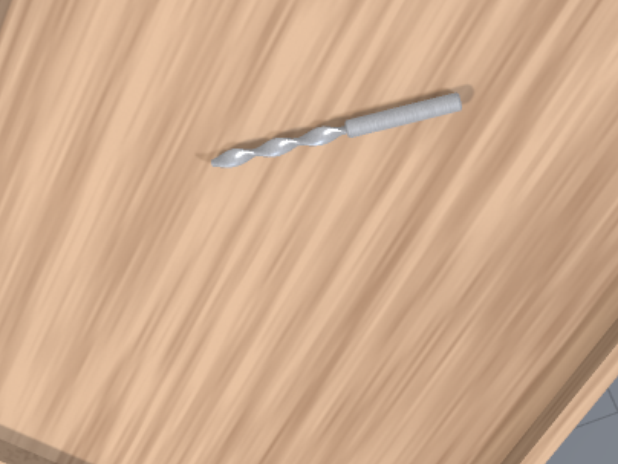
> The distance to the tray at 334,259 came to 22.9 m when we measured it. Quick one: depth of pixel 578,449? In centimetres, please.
~25.5 cm.
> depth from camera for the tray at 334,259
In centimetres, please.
I think there's been a mix-up: it looks like 22.9 cm, not 22.9 m.
